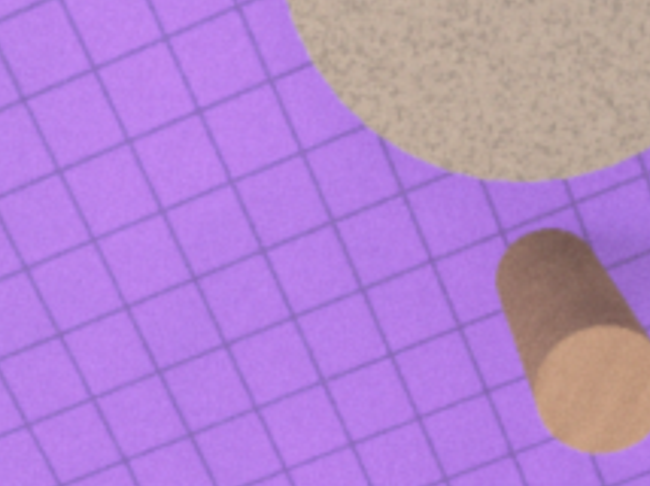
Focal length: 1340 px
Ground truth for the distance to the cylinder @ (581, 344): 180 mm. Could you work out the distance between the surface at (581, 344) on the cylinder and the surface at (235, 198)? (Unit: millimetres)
77 mm.
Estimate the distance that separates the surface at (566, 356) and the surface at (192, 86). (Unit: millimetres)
85 mm.
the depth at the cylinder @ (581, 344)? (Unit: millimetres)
180 mm.
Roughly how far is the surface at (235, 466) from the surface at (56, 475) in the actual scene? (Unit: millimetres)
33 mm.
